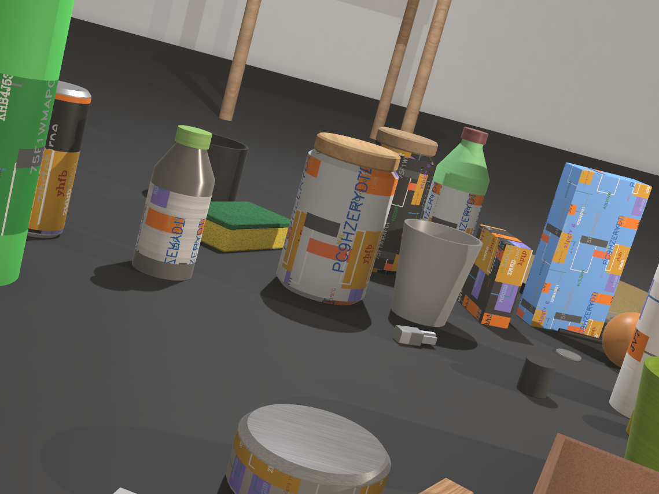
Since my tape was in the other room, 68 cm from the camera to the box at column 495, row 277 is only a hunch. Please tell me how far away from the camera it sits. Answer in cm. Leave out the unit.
94

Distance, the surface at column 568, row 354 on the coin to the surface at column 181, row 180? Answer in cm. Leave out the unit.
41

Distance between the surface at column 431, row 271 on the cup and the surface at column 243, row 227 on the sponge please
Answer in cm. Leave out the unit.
21

